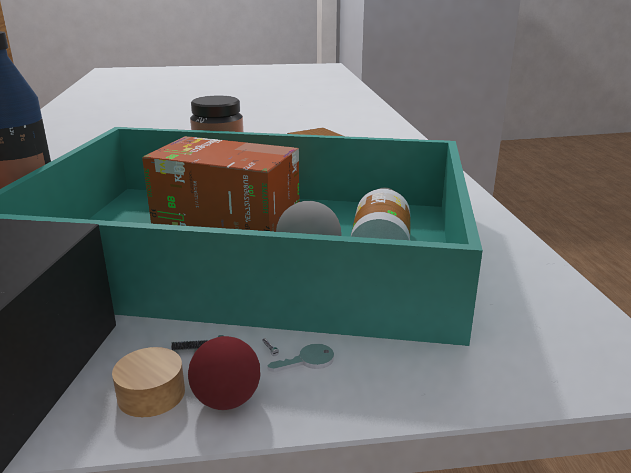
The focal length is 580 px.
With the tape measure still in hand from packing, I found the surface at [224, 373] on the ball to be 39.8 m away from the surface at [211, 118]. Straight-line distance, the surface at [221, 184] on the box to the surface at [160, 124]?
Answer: ~48.2 centimetres.
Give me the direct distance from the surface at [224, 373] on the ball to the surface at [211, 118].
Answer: I think there's been a mix-up: it looks like 39.8 centimetres, not 39.8 m.
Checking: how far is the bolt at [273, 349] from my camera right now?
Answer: ~39.1 centimetres.
